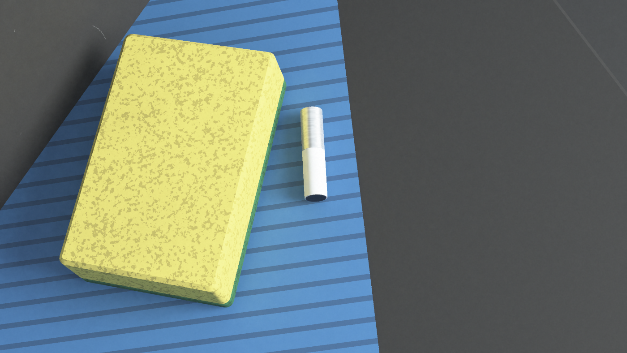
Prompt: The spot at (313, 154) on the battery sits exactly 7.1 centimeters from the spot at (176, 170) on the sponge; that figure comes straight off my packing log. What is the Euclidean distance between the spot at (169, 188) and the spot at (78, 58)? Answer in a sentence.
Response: I get 9.9 centimeters.

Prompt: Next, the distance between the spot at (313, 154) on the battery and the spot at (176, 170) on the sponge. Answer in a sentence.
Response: It's 7.1 centimeters, as stated.

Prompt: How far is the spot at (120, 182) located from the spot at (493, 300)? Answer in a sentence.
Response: I get 19.3 centimeters.

